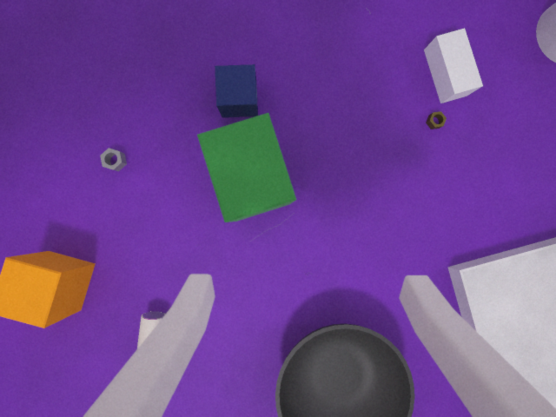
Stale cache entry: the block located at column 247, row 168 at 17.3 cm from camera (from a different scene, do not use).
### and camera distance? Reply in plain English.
Along the camera's viewing axis, the block located at column 247, row 168 is 17.6 cm out.

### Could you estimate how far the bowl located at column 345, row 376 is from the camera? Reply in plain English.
Measured from the camera, the bowl located at column 345, row 376 is 23.3 cm away.

